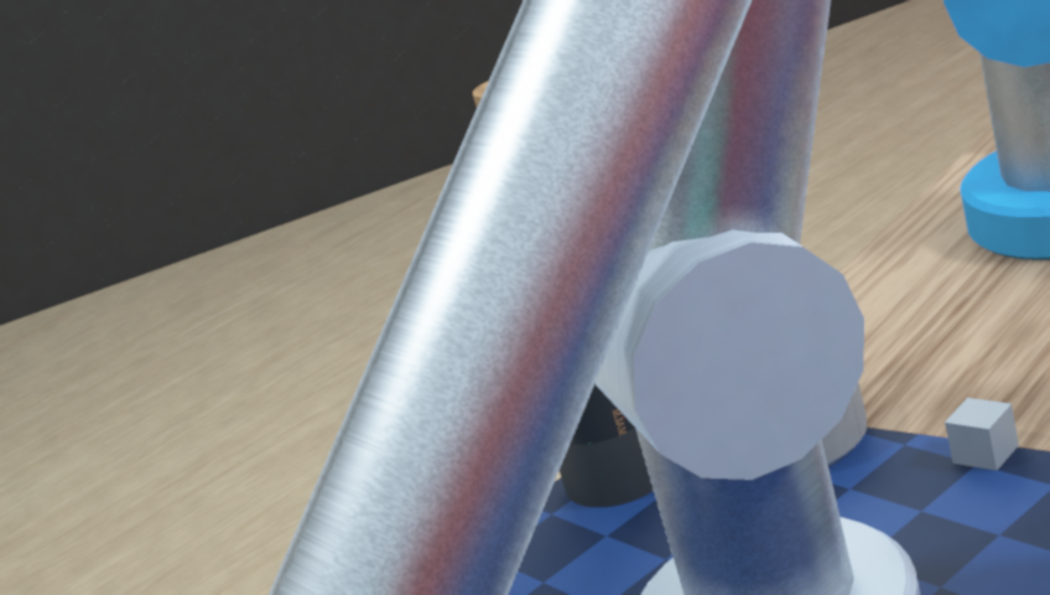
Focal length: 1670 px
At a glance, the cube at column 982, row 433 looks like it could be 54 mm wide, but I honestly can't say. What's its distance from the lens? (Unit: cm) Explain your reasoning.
Actual size ~ 3.5 cm
Edge pixels: (946, 428), (1016, 438)
Apparent size = sqrt((1016 - 946)**2 + (438 - 428)**2) = 71 px
Distance from the camera = focal length * actual size / apparent size = 1670 * 3.5 / 71 = 82.3 cm
